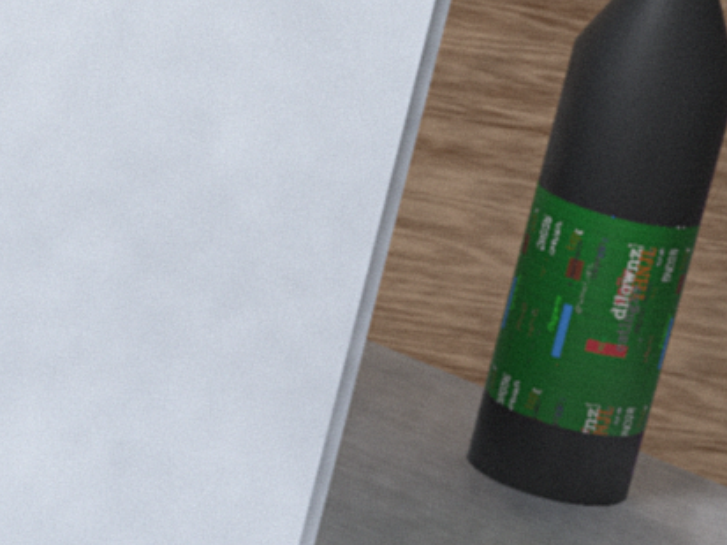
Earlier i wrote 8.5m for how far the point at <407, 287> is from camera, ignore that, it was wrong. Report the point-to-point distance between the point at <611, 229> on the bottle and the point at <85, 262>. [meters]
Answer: 0.39
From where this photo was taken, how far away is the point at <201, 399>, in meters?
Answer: 1.78
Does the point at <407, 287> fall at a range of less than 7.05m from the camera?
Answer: yes
